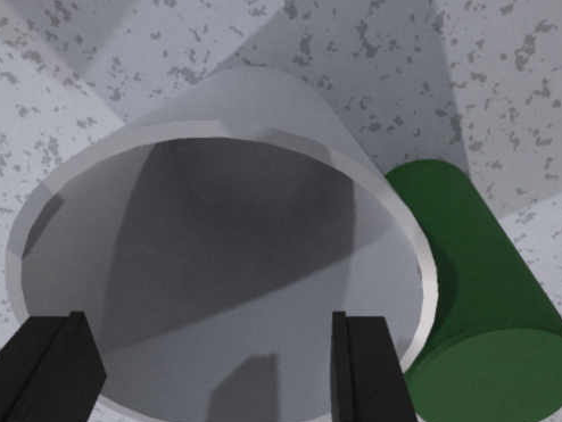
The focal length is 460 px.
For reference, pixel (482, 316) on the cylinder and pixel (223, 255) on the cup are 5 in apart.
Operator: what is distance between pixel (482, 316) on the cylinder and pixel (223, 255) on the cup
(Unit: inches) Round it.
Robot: 5 in
